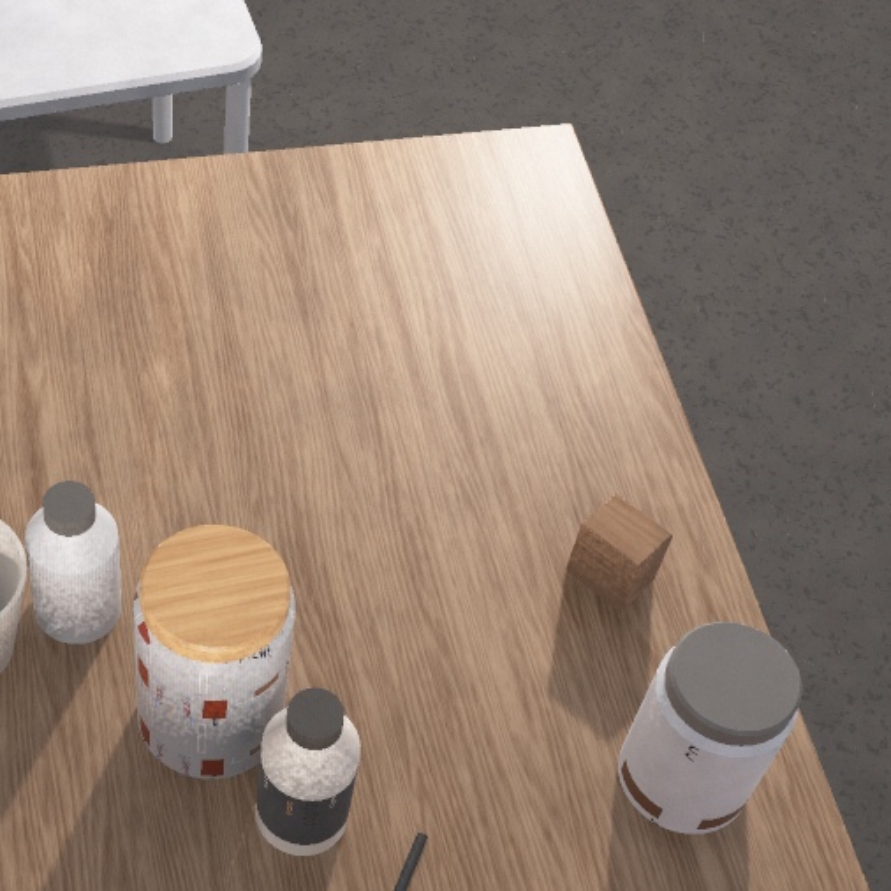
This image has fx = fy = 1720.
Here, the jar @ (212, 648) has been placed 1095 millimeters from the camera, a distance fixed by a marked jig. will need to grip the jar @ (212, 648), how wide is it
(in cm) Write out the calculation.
Depth ≈ 109.5 cm (as stated)
Edges: (136, 652), (289, 652)
Span in pixels = 289 − 136 = 153 px
Actual span = depth × span in pixels / focal length = 109.5 × 153 / 1720 = 9.7 cm
